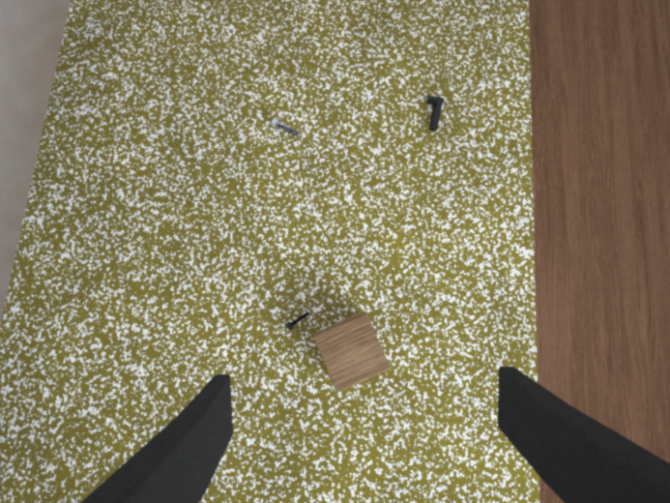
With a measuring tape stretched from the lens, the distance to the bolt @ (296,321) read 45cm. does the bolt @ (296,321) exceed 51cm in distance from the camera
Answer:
No
